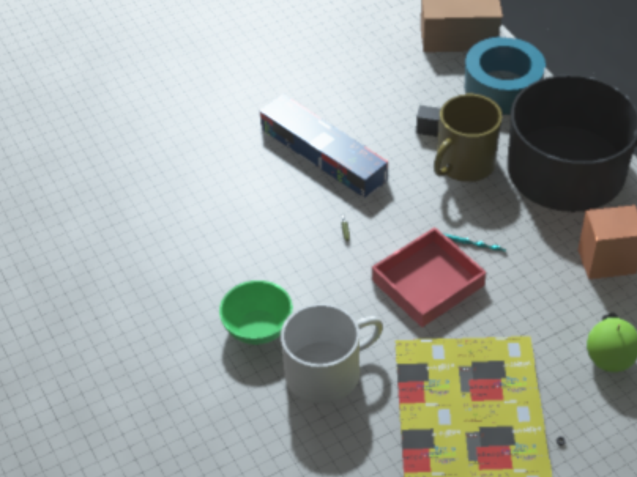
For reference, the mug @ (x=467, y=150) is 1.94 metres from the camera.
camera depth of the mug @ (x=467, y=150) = 1.94 metres
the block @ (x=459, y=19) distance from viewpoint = 2.16 metres
